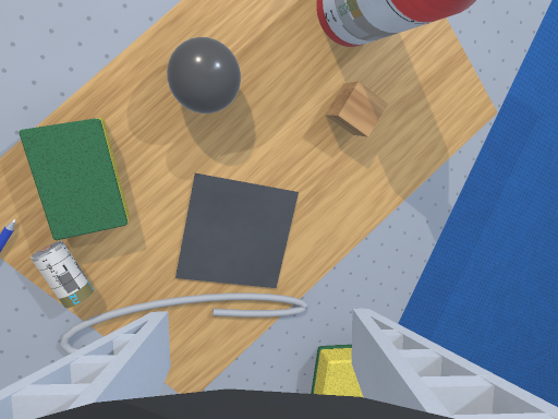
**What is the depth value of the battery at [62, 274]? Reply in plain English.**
The range from the camera to the battery at [62, 274] is 0.322 meters.

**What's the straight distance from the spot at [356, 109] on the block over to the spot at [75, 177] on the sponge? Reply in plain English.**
A straight line from the spot at [356, 109] on the block to the spot at [75, 177] on the sponge would be 0.237 meters long.

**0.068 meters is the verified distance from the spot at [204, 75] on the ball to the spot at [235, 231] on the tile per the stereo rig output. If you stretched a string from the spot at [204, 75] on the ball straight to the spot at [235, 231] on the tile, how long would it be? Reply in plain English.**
Taking depth into account, the spot at [204, 75] on the ball and the spot at [235, 231] on the tile are 0.068 meters apart.

